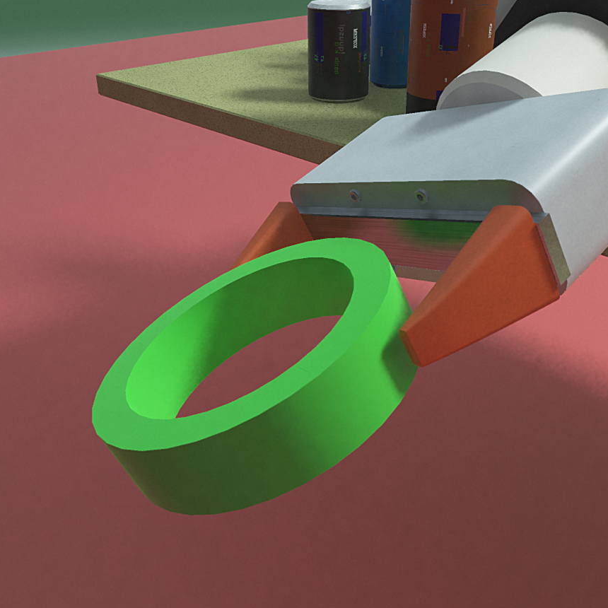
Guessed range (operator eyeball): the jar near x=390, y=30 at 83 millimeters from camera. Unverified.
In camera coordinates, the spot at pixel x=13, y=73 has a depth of 4402 millimeters.
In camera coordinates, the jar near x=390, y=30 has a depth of 906 millimeters.
